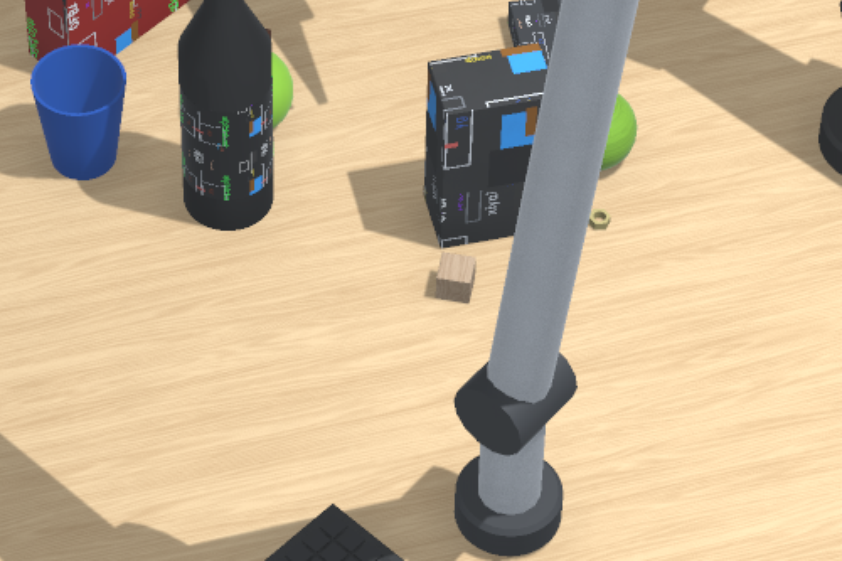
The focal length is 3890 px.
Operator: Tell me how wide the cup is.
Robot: Approximately 7 cm.
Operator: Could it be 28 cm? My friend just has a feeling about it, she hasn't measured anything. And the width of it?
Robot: Approximately 7 cm.
